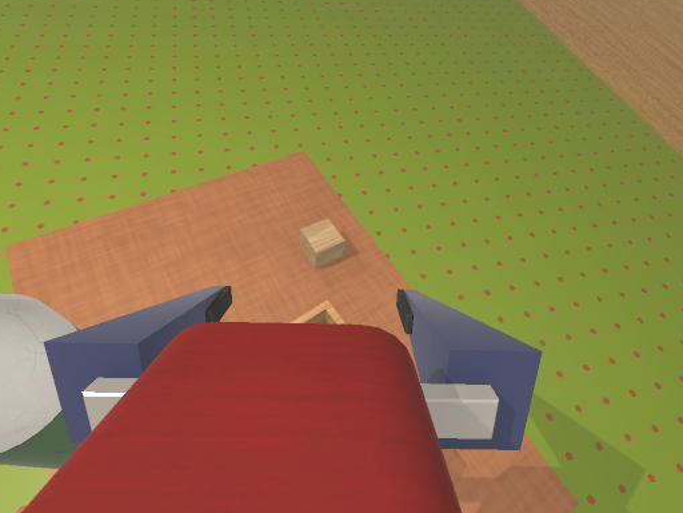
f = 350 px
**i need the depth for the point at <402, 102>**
Approx. 0.516 metres.

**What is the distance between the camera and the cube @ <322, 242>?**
Approx. 0.326 metres.

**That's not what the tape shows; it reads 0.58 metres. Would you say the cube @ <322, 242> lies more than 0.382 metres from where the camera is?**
Yes.

